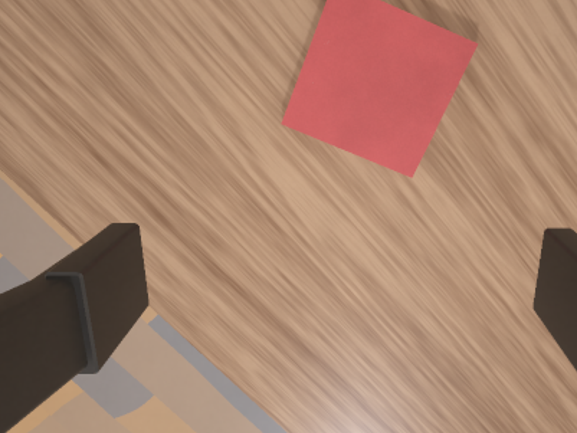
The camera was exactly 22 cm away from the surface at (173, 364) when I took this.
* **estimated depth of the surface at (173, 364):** 22 cm
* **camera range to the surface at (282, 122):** 15.9 cm
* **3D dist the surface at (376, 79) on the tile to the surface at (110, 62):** 9.5 cm
